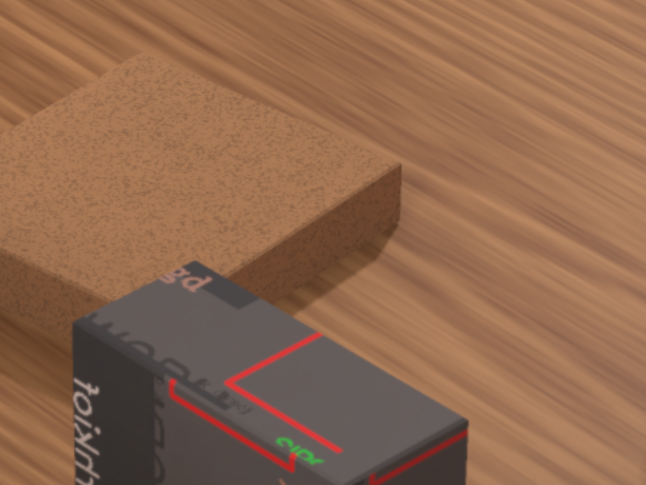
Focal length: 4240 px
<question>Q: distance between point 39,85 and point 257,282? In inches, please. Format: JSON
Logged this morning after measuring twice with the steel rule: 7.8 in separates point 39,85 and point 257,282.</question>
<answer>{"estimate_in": 7.8}</answer>
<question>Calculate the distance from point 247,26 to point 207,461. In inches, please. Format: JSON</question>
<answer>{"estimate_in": 24.5}</answer>
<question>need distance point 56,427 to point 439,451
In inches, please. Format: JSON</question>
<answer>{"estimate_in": 15.4}</answer>
